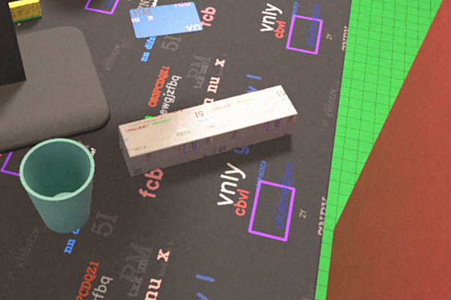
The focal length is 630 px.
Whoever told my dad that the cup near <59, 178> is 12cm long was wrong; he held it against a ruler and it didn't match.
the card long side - 8cm
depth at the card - 81cm
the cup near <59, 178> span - 9cm
